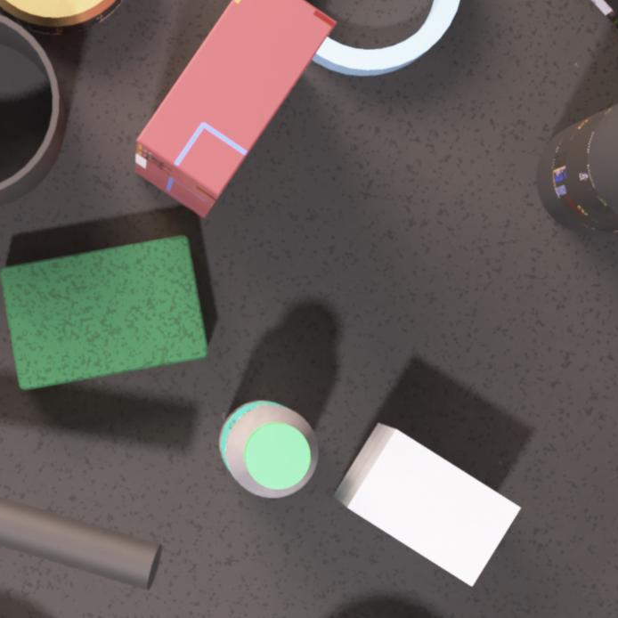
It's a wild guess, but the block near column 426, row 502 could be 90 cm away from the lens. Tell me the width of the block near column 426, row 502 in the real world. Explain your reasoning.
Distance ≈ 95.0 cm
Endpoints: (401, 541), (450, 464)
Apparent span = √((450 − 401)² + (541 − 464)²) = 91 px
Focal length ≈ 1960 px
Physical span = distance × apparent span / focal length = 95.0 × 91 / 1960 = 4.4 cm
